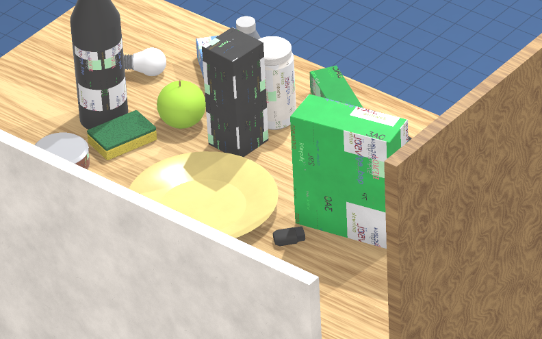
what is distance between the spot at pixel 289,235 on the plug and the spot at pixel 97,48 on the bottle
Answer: Roughly 43cm in a straight line.
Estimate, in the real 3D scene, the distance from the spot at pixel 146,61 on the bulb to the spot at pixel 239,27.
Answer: approx 17cm
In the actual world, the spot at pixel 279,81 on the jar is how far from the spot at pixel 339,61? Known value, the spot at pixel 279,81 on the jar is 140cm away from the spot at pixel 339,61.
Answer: 140cm
